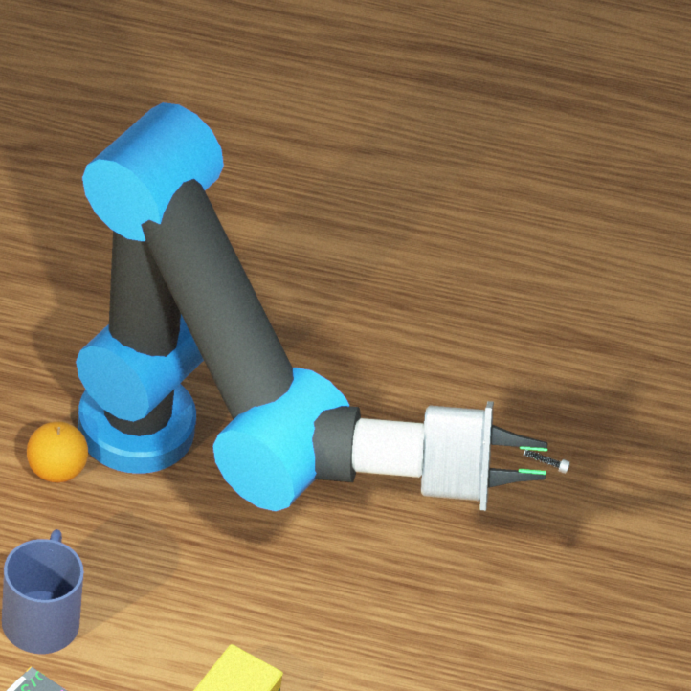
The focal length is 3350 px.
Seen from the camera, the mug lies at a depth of 3.52 m.
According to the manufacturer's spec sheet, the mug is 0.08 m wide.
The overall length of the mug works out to 0.12 m.
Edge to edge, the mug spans 0.08 m.
